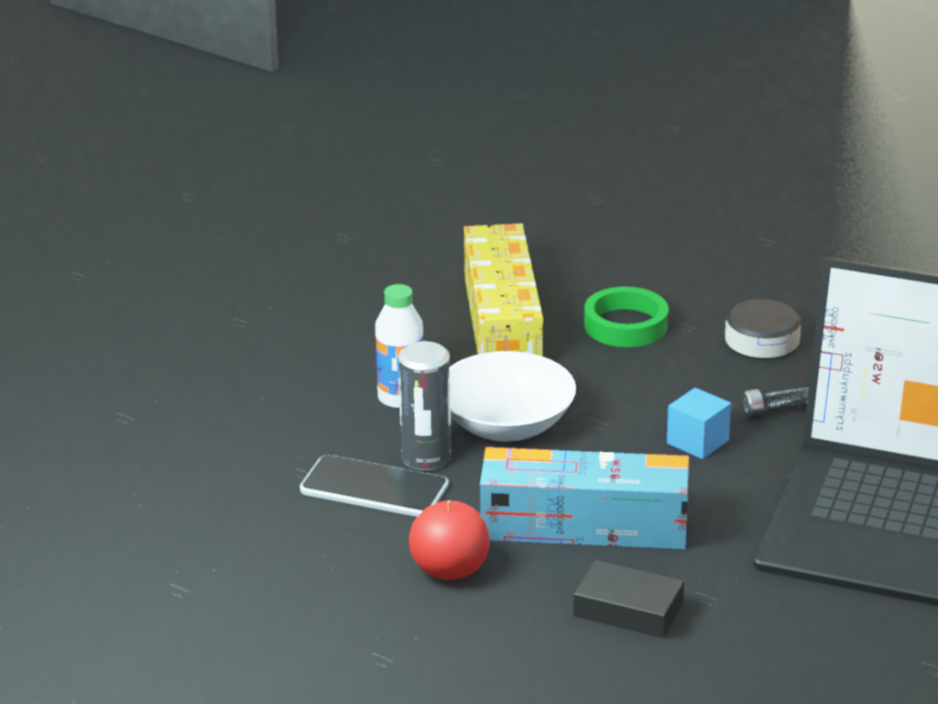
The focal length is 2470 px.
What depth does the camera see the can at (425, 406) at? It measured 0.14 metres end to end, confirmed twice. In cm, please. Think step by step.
True size ≈ 14.0 cm, as given
Edges: (423, 342), (426, 470)
Size in the image = sqrt((426 - 423)^2 + (470 - 342)^2) = 128 px
Distance = focal length * true size / size in the image = 2470 * 14.0 / 128 = 270.2 cm
